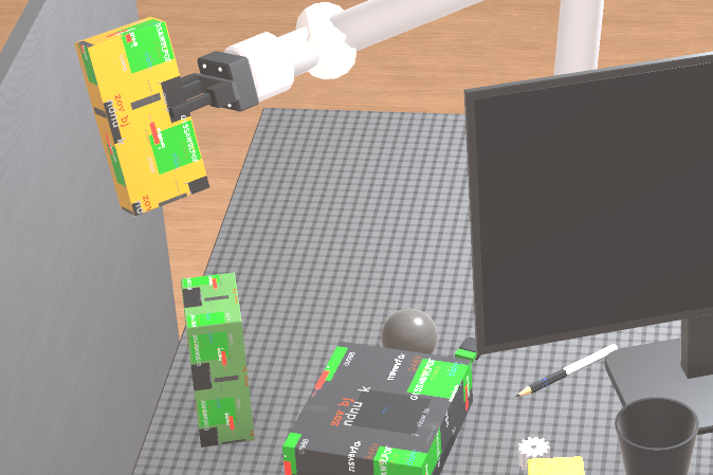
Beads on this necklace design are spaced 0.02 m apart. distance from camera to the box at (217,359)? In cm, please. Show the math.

Actual span ≈ 18.9 cm
Endpoints: (207, 276), (228, 442)
Span in pixels = √((228 − 207)² + (442 − 276)²) = 167 px
Focal length ≈ 2490 px
Depth = focal length × actual span / span in pixels = 2490 × 18.9 / 167 = 281.8 cm
